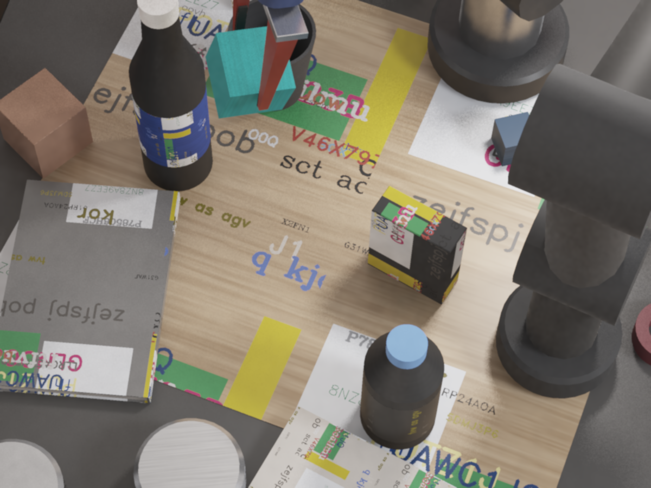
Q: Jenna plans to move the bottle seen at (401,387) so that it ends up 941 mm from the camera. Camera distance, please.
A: 1206 mm
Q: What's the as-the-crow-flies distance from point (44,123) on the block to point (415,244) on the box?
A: 331 mm
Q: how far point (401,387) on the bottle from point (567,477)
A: 174 mm
